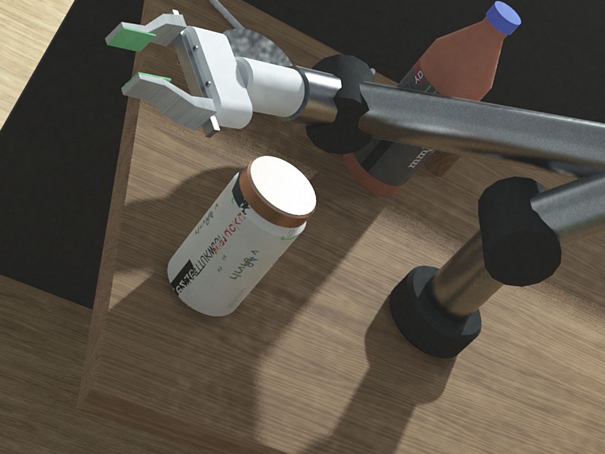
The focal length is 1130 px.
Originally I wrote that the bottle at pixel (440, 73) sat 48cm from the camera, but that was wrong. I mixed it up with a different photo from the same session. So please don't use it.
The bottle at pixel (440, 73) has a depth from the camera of 103.2cm.
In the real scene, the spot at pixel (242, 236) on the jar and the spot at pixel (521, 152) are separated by 26.8cm, point to point.
